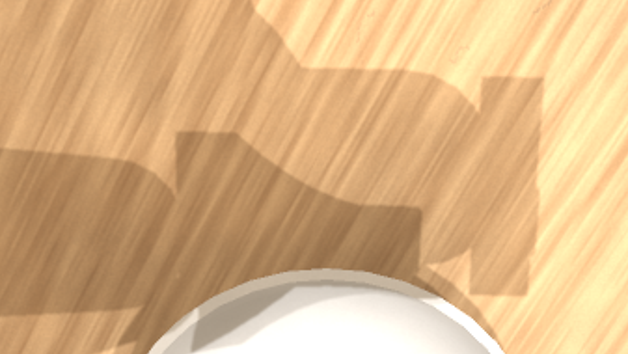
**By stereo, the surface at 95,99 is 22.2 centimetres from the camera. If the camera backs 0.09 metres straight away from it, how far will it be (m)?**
0.312 metres

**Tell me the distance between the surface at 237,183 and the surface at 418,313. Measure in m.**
0.062 metres

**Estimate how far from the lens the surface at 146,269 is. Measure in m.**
0.234 metres

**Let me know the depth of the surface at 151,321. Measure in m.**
0.238 metres

